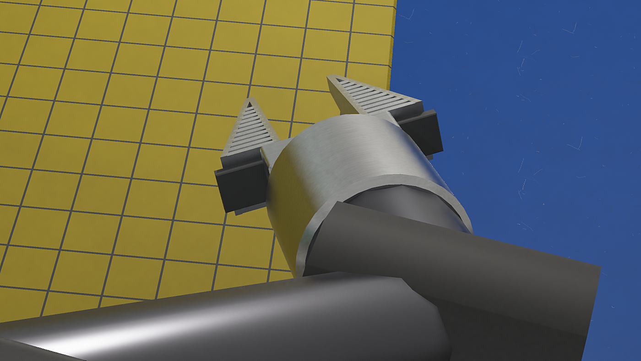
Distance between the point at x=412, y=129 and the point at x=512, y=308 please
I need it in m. Measured in 3D, the distance from the point at x=412, y=129 to the point at x=512, y=308 is 0.208 m.
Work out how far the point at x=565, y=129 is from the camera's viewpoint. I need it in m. Seen from the camera, the point at x=565, y=129 lies at a depth of 1.861 m.
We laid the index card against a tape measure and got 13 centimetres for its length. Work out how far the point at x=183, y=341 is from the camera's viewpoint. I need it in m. In camera coordinates, the point at x=183, y=341 has a depth of 0.384 m.
